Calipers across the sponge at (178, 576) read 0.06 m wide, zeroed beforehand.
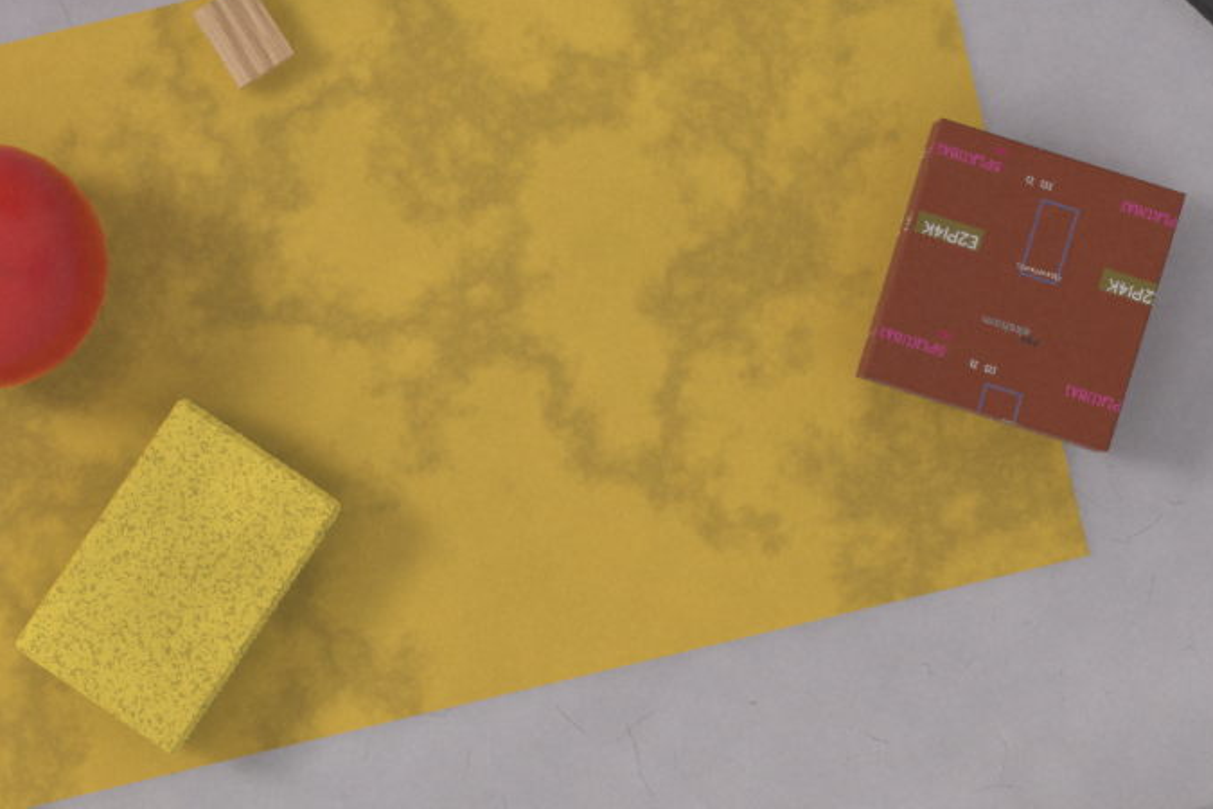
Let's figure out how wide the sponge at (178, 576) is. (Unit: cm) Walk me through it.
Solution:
Actual size ≈ 6.0 cm (from the question)
There's nothing to calculate: the width is 6.0 cm.
